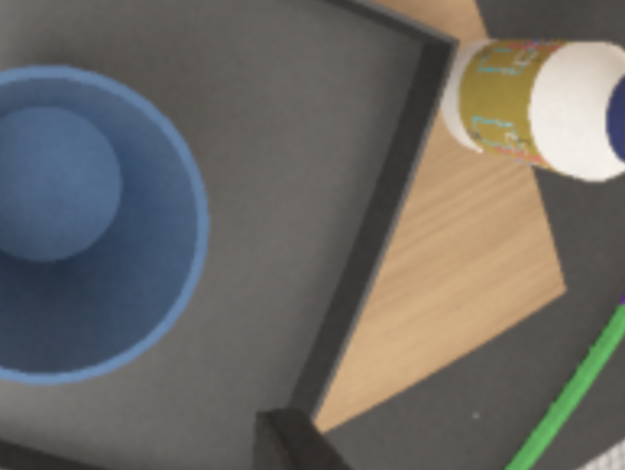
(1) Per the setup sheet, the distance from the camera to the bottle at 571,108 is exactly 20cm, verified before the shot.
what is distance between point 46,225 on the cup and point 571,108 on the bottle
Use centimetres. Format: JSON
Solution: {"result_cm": 15}
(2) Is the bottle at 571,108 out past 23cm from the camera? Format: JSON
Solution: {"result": false}
